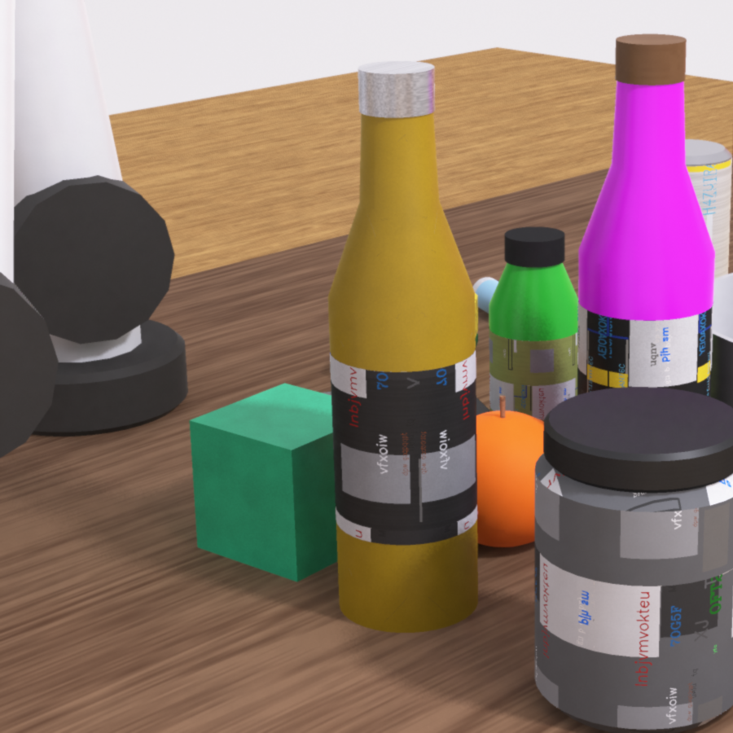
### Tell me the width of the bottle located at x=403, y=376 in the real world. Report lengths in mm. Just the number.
59

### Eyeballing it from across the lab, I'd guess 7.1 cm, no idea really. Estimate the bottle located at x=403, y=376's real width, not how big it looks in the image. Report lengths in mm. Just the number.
59

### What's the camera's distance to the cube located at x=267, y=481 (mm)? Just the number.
815

